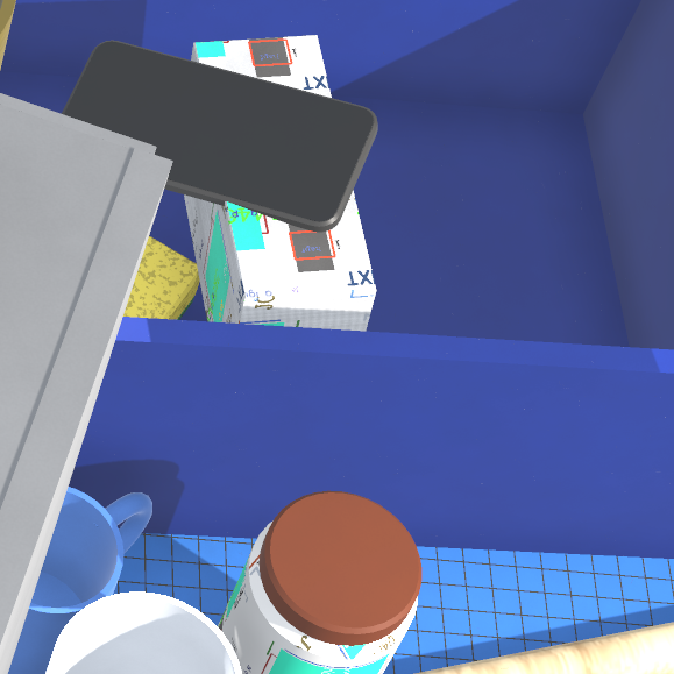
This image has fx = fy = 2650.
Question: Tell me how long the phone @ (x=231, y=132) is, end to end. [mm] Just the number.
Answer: 152

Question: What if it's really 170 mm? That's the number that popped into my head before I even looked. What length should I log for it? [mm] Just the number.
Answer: 152

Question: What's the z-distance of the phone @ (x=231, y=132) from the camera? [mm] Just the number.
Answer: 1302

